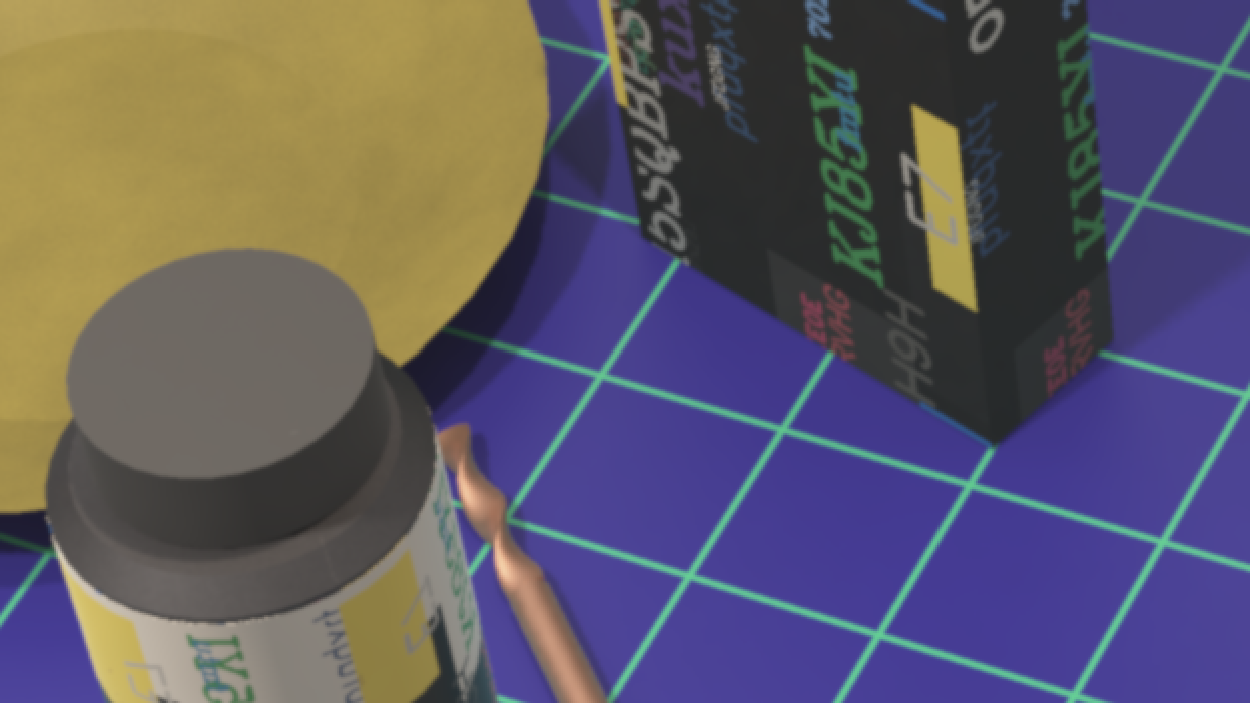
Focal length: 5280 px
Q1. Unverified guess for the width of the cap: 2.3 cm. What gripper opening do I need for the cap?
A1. 4 cm.

